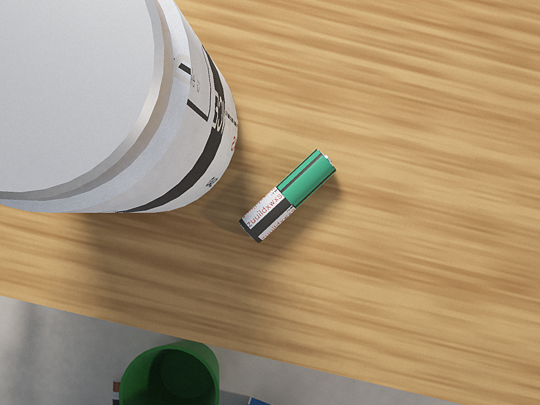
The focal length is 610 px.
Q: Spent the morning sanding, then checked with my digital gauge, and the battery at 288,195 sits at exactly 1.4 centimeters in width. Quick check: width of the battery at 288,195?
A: 1.4 centimeters
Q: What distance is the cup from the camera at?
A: approx. 60.6 centimeters
